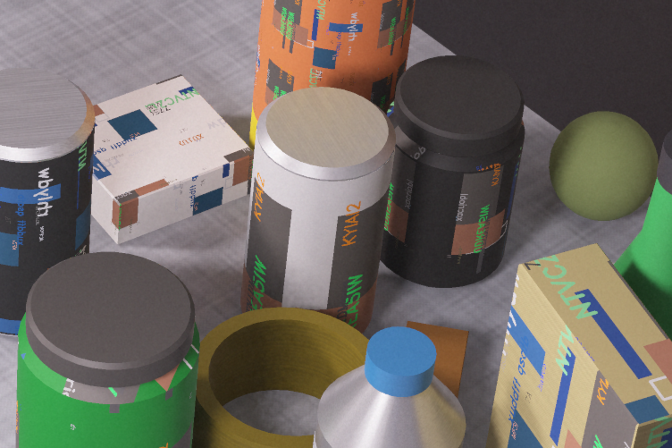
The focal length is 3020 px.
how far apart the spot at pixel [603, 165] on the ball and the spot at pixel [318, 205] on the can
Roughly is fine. Around 0.2 metres.
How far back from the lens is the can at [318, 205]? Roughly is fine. Around 1.4 metres.
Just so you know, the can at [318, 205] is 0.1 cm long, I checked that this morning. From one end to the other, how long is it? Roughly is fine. I think there's been a mix-up: it looks like 0.1 metres, not 0.1 cm.
